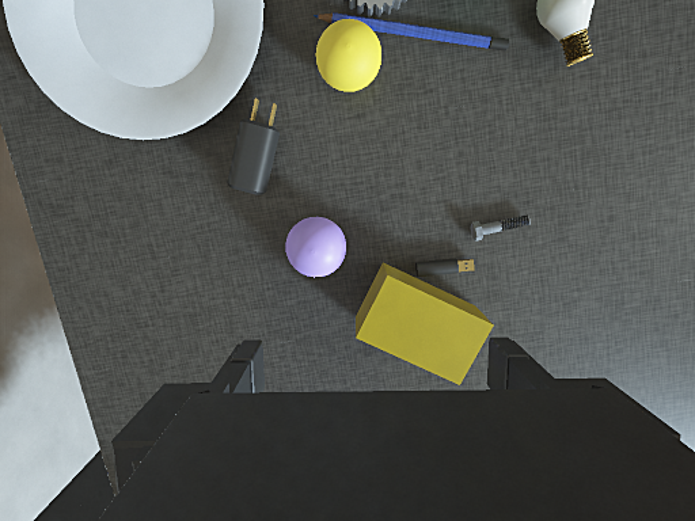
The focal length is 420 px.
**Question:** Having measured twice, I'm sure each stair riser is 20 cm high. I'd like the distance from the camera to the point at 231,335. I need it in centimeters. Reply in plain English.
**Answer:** That's 33.4 cm.

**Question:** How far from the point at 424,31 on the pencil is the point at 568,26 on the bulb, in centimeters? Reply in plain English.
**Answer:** Straight line: 9 cm.

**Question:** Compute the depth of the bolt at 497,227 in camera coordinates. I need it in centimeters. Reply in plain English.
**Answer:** Approximately 30.5 cm.

